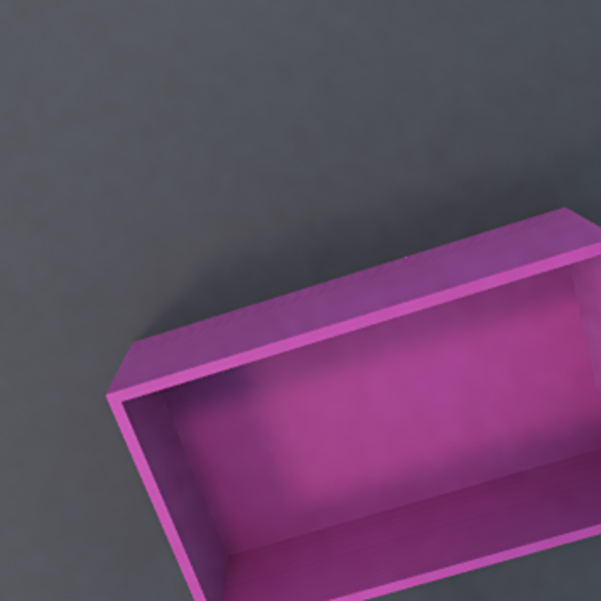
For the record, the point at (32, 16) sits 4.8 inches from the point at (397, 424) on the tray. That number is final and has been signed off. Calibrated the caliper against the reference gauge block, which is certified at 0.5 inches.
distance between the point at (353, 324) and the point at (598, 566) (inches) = 4.3
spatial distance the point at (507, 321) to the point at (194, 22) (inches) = 3.8
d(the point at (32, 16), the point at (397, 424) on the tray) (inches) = 4.8
